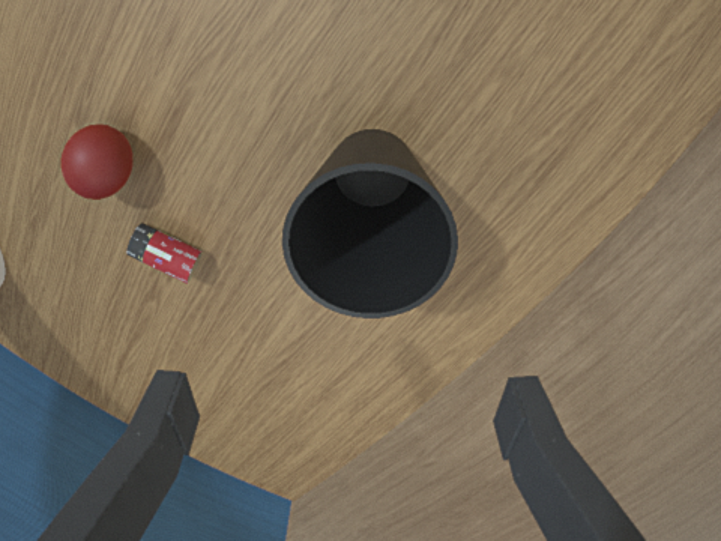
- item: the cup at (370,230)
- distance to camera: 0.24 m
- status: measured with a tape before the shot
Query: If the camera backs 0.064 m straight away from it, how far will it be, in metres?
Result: 0.304 m
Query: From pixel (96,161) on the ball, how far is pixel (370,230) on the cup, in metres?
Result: Approx. 0.155 m
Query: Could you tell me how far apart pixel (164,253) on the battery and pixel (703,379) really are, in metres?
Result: Approx. 1.499 m
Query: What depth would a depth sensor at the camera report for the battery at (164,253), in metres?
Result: Approx. 0.262 m
